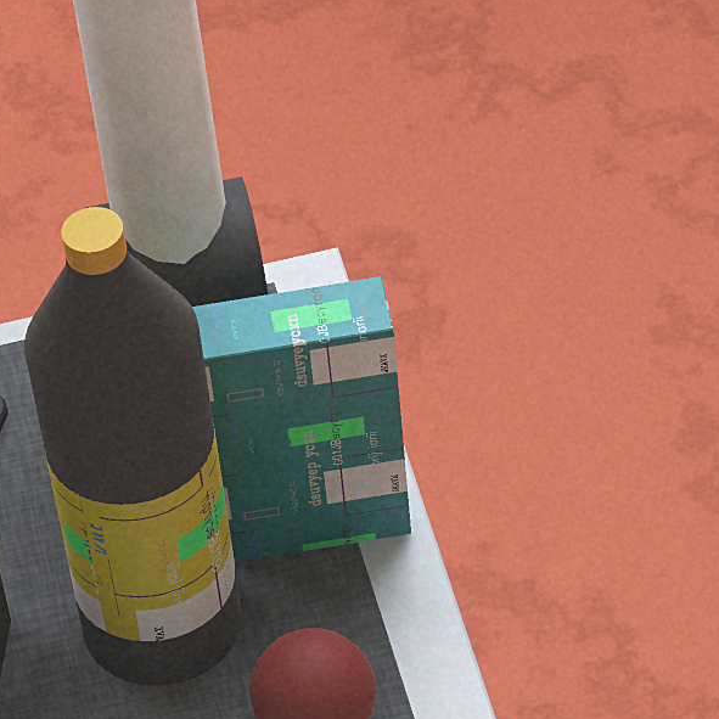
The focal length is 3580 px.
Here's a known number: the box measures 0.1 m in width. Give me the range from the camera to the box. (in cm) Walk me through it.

True span = 10.0 cm (from the question)
Opposite edges: (215, 434), (399, 404)
Span in the image = sqrt((399 - 215)^2 + (434 - 404)^2) = 186 px
Depth = focal length * true span / span in the image = 3580 * 10.0 / 186 = 192.5 cm
